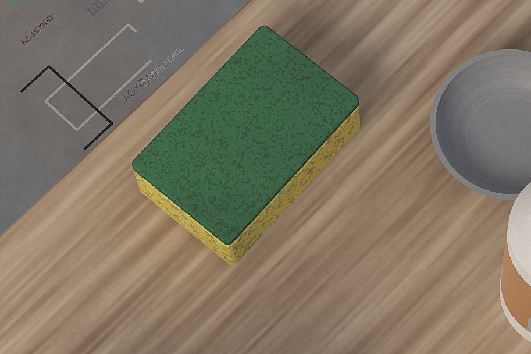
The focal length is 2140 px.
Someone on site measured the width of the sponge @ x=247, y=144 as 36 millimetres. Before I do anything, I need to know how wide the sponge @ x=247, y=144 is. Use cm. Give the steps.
Physical span: about 3.6 cm, as given
So the width is 3.6 cm.
